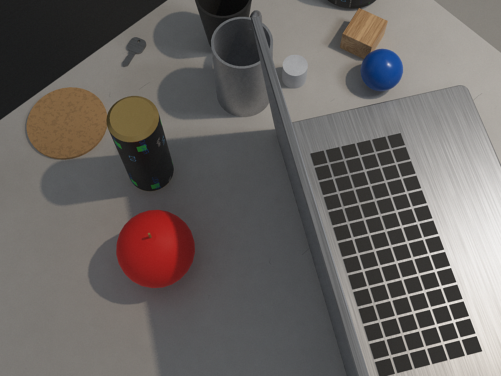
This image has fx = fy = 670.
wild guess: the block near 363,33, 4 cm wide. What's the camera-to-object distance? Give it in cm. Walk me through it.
True span ≈ 4.5 cm
Endpoints: (347, 26), (379, 41)
Apparent span = √((379 − 347)² + (41 − 26)²) = 35 px
Distance from the camera = focal length × true span / apparent span = 670 × 4.5 / 35 = 86.1 cm
